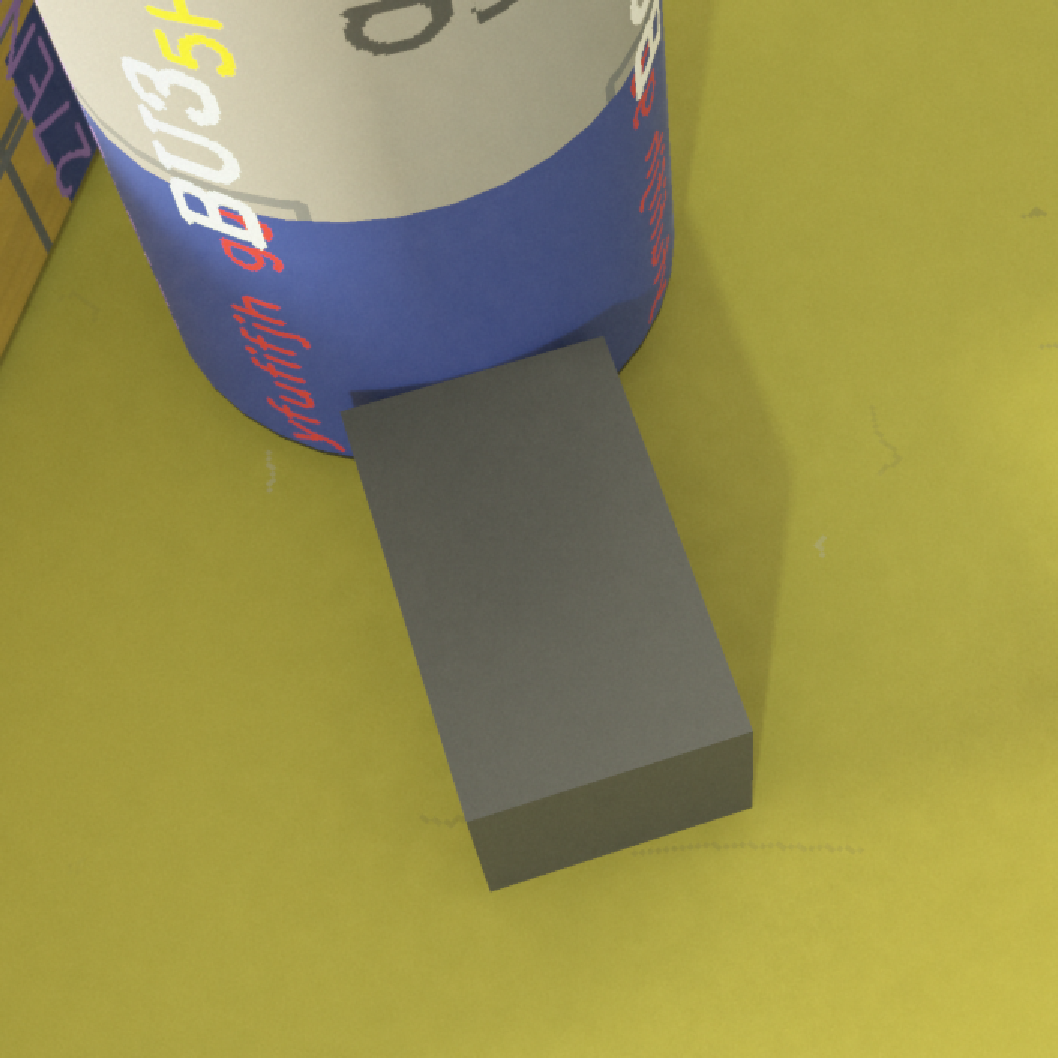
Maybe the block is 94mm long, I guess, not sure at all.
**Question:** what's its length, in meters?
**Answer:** Approx. 0.057 m

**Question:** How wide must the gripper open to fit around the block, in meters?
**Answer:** Approx. 0.032 m

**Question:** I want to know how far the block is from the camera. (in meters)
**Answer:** Approx. 0.226 m

